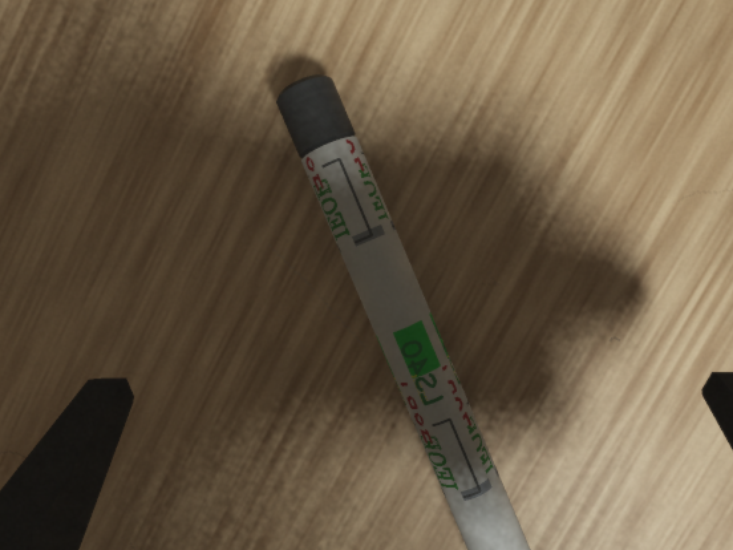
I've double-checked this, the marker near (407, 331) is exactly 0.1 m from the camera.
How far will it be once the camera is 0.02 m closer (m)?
0.08
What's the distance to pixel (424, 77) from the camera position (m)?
0.11
